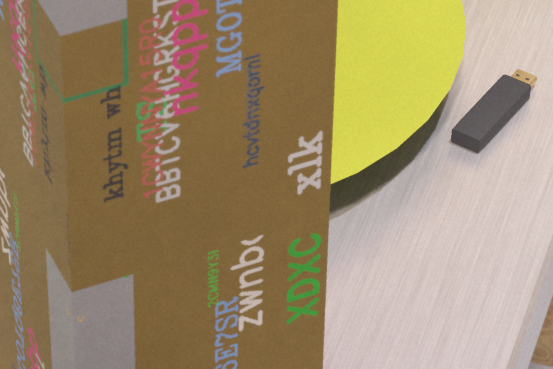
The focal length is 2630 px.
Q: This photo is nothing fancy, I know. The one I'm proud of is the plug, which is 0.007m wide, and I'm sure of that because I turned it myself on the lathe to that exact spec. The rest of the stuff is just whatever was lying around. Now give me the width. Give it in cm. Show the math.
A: Actual size = 0.7 cm (from the question)
No estimate is needed, so the answer is 0.7 cm.
